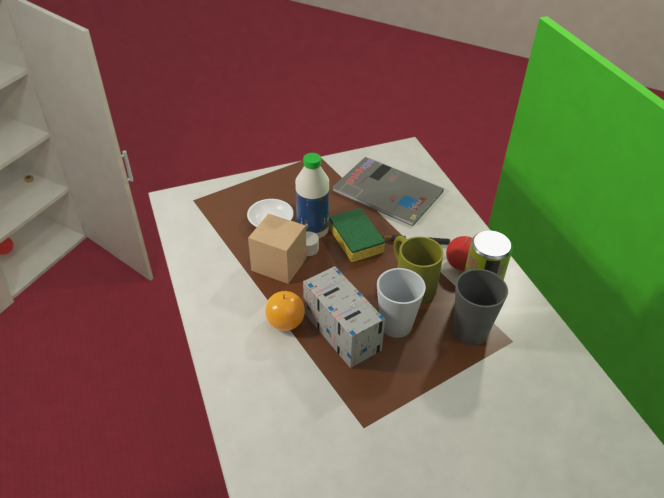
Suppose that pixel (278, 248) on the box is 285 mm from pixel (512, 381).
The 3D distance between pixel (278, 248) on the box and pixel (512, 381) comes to 285 mm.
